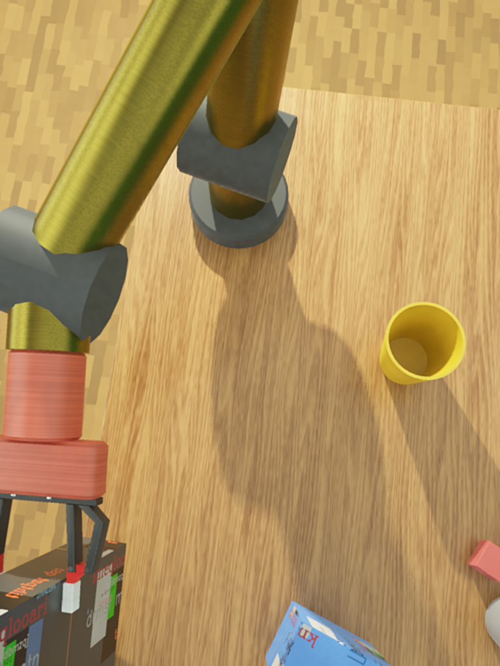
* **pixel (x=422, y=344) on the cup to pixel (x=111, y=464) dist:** 40.1 cm
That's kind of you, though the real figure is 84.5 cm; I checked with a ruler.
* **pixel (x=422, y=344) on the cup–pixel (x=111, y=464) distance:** 84.5 cm
